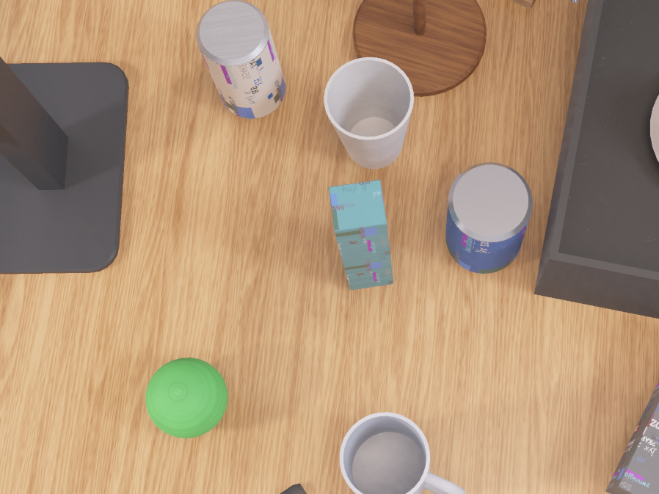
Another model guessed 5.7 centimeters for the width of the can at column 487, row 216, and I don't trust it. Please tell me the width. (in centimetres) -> 7
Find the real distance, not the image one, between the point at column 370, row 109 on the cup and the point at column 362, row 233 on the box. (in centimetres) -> 23.2
